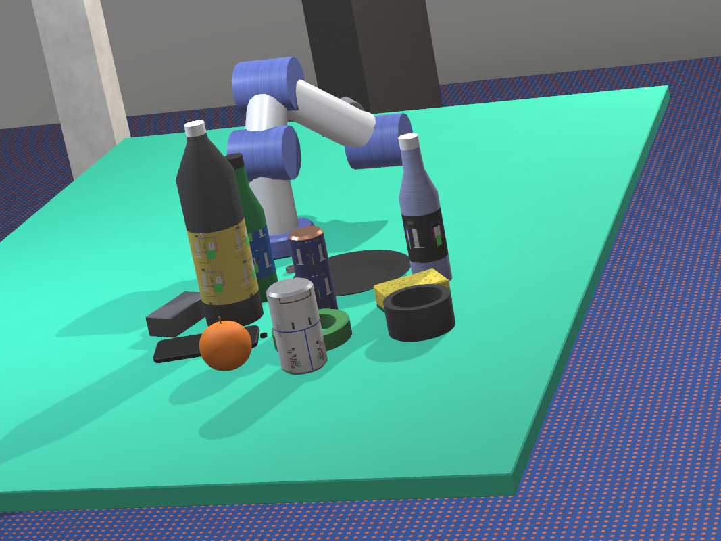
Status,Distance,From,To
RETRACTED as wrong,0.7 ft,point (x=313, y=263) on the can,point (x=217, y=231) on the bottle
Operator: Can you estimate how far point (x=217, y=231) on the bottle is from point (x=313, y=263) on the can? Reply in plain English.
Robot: The distance is about 0.5 ft.
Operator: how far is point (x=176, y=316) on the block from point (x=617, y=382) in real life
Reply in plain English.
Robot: Around 6.3 ft.
